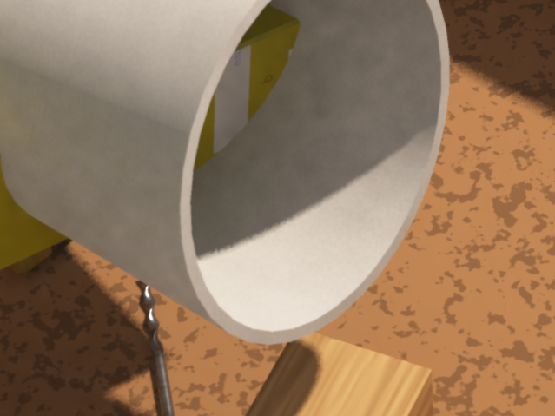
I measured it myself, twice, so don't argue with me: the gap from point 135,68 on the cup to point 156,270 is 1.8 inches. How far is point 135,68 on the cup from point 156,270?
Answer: 1.8 inches
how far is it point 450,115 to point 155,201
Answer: 8.4 inches
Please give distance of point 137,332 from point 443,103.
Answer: 5.2 inches
